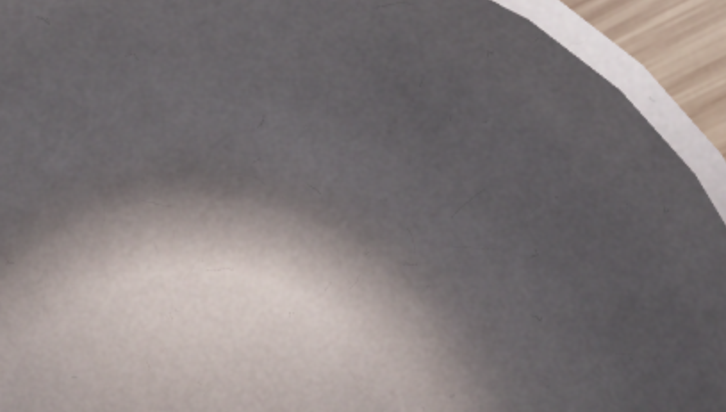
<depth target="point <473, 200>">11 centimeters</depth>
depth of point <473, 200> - 11 centimeters
